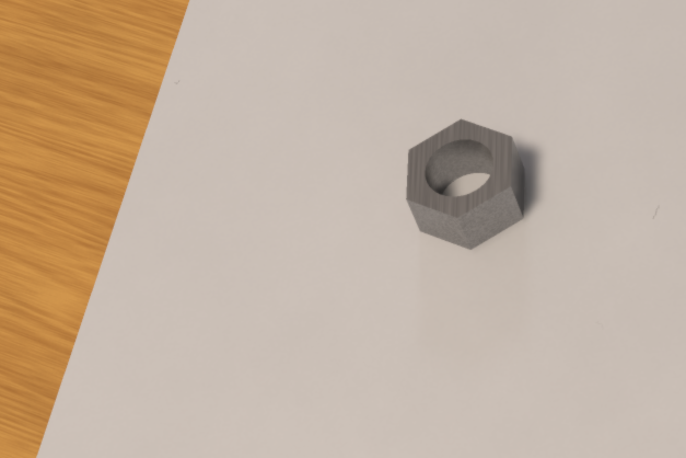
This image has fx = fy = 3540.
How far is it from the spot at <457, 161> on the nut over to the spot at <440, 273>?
about 2.2 cm
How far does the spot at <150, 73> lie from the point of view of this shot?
about 105.6 cm
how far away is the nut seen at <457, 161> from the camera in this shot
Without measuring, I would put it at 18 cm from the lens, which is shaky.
about 64.2 cm
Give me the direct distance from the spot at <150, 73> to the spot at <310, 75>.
about 39 cm
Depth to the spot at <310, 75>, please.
about 67 cm
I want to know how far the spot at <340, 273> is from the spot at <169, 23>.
about 43.5 cm
